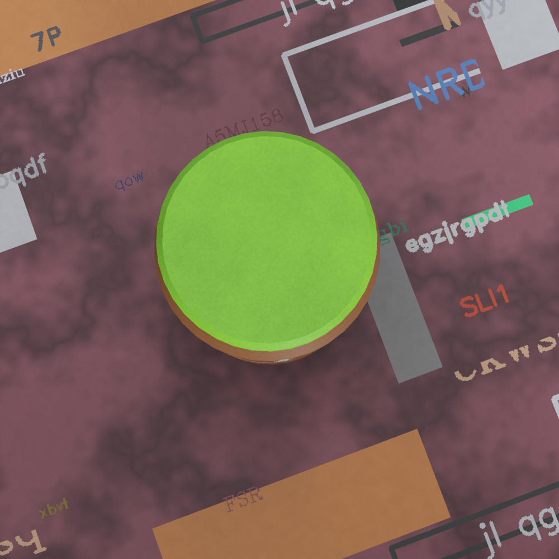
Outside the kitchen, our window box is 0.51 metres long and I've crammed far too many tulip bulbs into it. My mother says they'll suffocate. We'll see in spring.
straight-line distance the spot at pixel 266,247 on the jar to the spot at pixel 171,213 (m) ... 0.03
